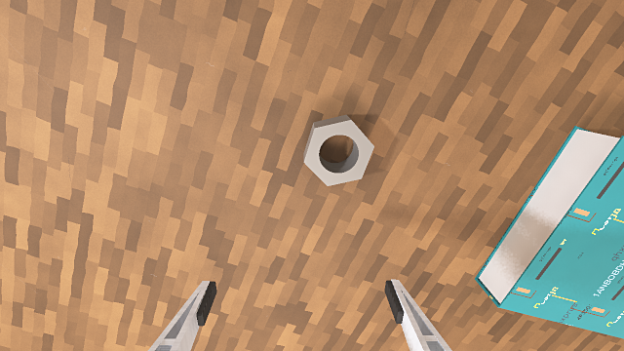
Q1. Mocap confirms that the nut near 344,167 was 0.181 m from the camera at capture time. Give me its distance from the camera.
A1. 0.181 m

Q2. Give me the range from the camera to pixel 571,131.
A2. 0.189 m

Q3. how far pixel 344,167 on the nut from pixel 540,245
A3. 0.146 m

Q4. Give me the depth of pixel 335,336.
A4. 0.253 m

